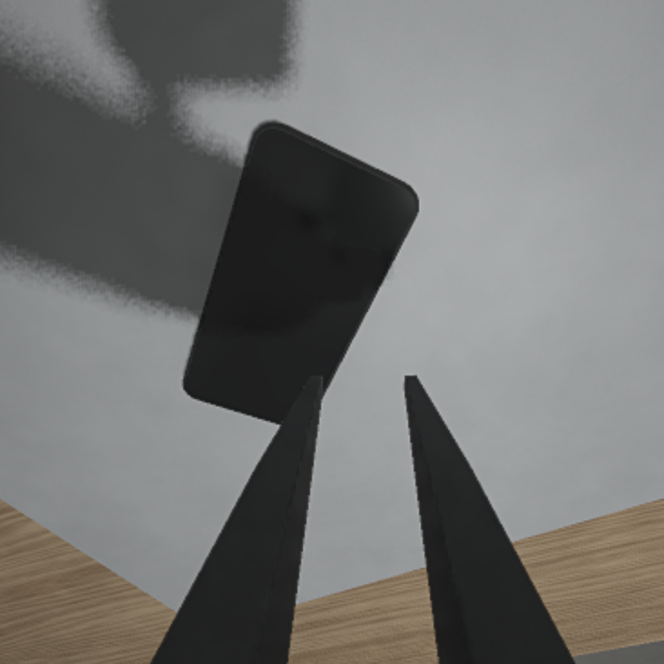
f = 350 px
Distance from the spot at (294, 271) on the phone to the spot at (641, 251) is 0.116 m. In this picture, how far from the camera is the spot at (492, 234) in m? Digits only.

0.106

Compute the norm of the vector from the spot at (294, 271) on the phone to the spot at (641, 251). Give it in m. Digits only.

0.116

